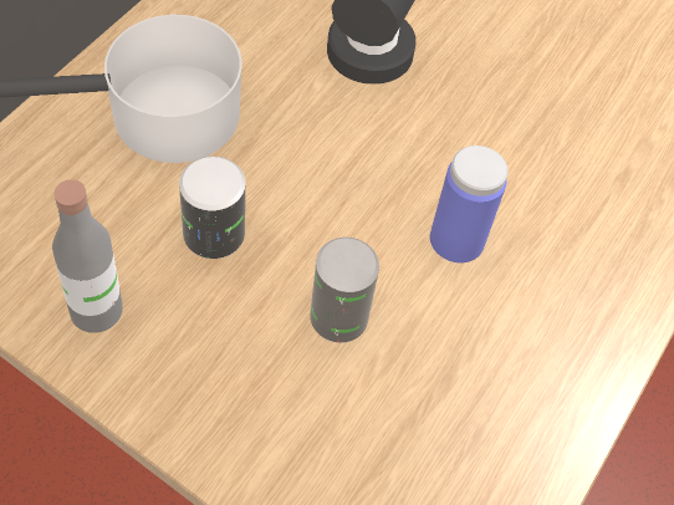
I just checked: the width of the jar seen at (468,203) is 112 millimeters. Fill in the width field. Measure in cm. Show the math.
Actual size = 11.2 cm (as stated)
So the width is 11.2 cm.
